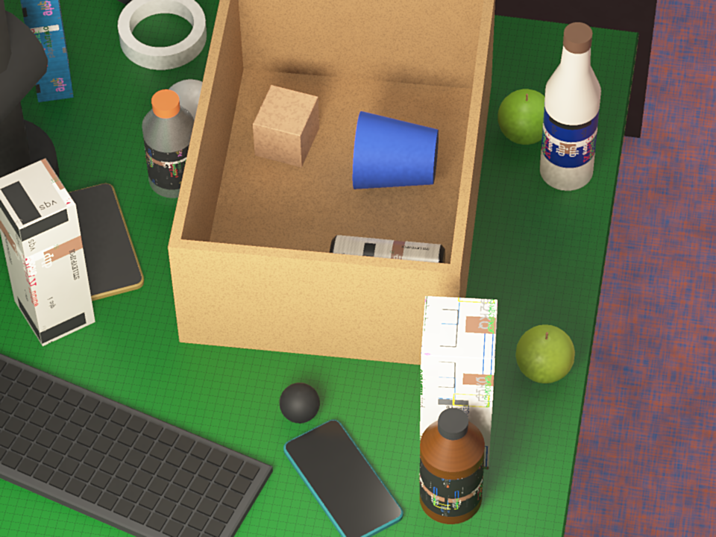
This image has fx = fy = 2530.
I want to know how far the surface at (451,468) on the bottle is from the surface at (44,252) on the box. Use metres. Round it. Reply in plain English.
About 0.5 m.
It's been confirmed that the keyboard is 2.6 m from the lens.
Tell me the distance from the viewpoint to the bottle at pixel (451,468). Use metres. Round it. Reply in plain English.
Depth: 2.5 m.
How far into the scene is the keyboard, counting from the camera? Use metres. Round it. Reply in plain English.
It's 2.6 m.
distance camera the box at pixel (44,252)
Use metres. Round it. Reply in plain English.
It's 2.6 m away.
